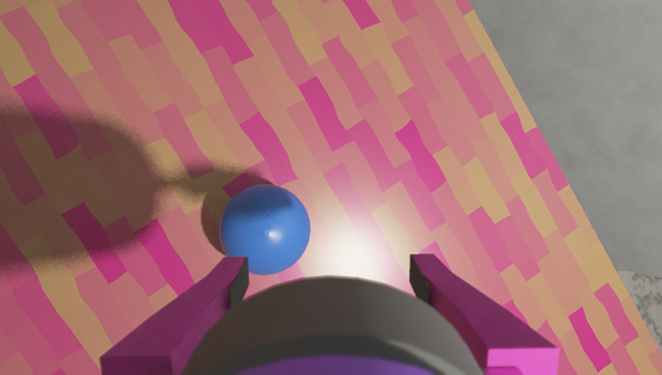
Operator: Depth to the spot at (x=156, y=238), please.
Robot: 322 mm.
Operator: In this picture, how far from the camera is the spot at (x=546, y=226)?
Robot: Estimated at 387 mm.
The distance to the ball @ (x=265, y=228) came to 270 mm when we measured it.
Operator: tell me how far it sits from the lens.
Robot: The camera is 270 mm from the ball @ (x=265, y=228).
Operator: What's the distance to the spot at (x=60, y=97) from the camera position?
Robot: It's 310 mm away.
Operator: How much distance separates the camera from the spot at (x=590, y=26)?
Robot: It's 555 mm away.
